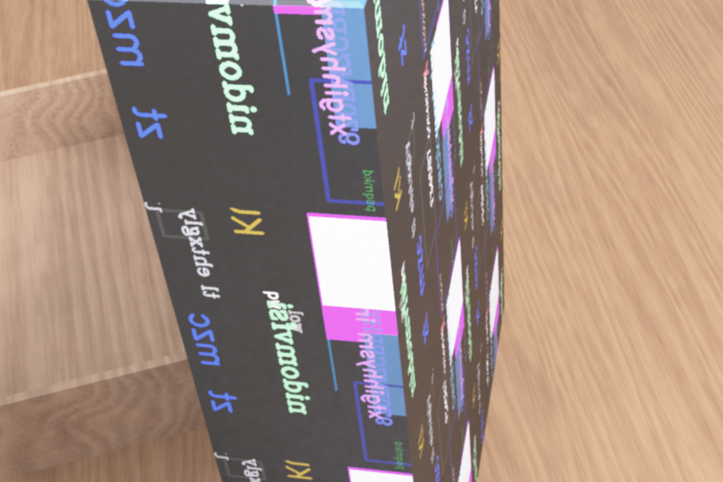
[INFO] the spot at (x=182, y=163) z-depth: 0.257 m
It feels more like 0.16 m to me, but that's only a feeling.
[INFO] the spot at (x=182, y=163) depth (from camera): 0.257 m
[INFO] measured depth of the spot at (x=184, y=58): 0.238 m
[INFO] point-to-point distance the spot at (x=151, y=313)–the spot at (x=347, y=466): 0.262 m
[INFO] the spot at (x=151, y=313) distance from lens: 0.564 m
